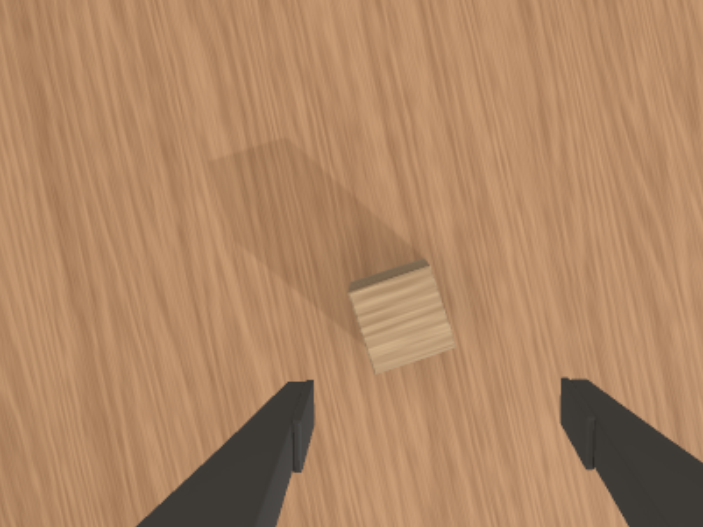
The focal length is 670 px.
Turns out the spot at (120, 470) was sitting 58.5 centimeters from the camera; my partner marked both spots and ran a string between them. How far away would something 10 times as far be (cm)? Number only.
585

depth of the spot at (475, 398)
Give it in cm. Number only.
56.9

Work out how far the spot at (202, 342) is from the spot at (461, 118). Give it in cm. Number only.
28.3

